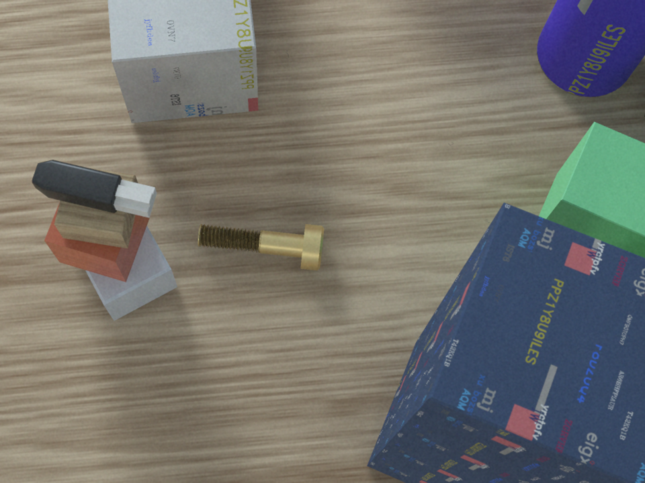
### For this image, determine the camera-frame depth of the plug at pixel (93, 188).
417 mm

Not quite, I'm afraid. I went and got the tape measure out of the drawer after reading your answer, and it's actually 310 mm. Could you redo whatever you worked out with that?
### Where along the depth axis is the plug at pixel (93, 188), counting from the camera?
310 mm

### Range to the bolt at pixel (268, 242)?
373 mm

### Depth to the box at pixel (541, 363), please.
221 mm

